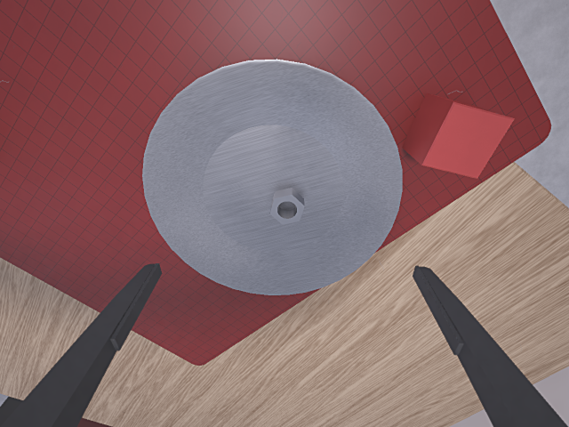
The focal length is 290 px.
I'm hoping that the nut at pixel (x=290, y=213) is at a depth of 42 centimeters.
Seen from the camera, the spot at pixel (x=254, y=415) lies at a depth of 54.5 centimeters.
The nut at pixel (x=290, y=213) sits 30.8 centimeters from the camera.
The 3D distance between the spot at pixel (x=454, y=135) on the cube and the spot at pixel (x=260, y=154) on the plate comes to 16.7 centimeters.
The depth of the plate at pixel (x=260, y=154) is 28.4 centimeters.
